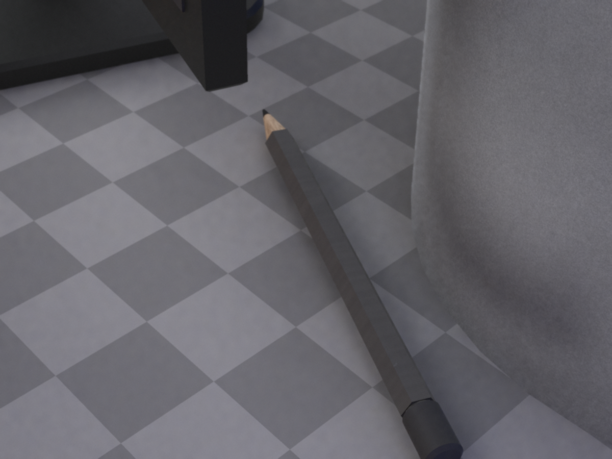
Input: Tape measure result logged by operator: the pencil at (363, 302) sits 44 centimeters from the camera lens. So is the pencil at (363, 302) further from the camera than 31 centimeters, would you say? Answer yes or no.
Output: yes
